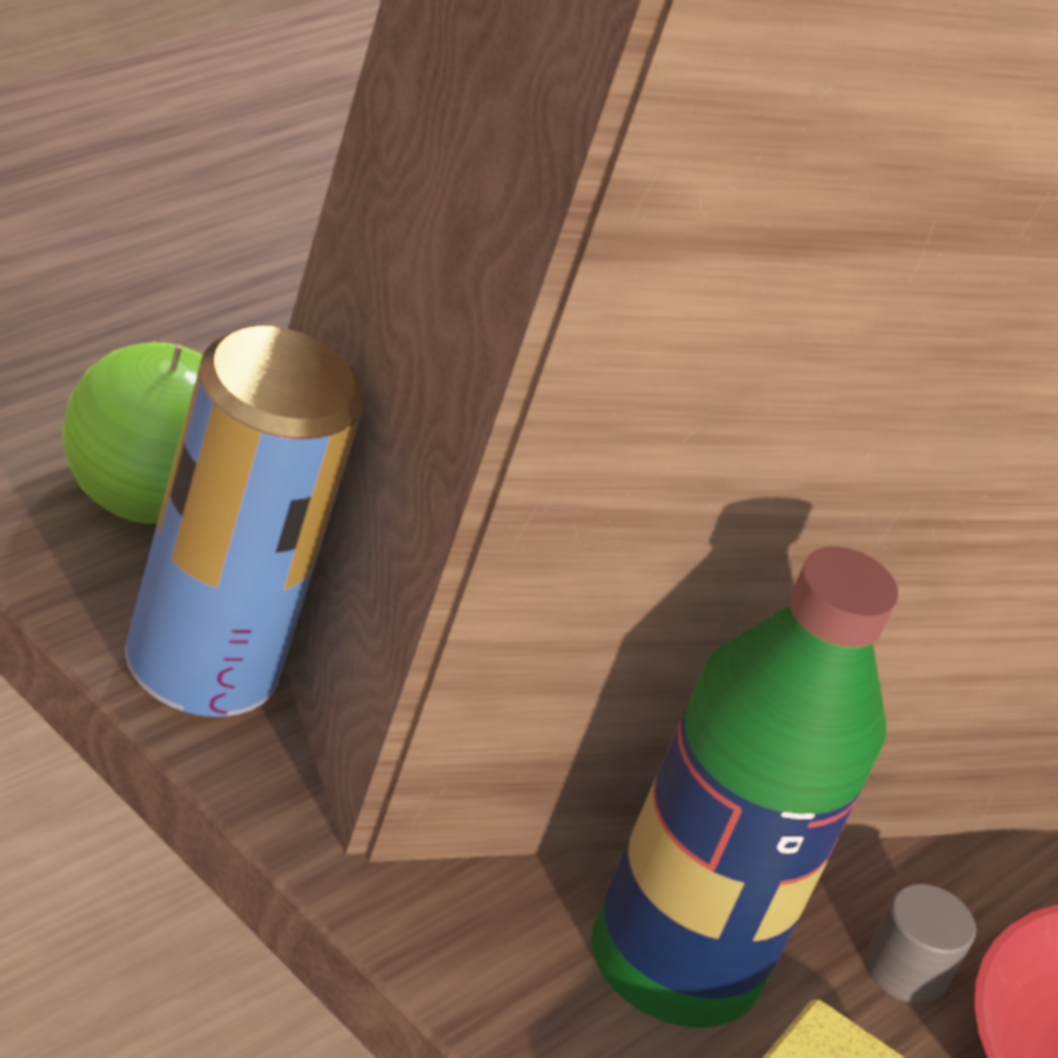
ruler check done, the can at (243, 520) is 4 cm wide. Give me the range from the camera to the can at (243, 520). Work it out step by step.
Actual size = 4.0 cm (from the question)
Edge pixels: (162, 501), (319, 543)
Apparent size = √((319 − 162)² + (543 − 501)²) = 163 px
Focal length ≈ 3030 px
Depth = focal length × actual size / apparent size = 3030 × 4.0 / 163 = 74.4 cm
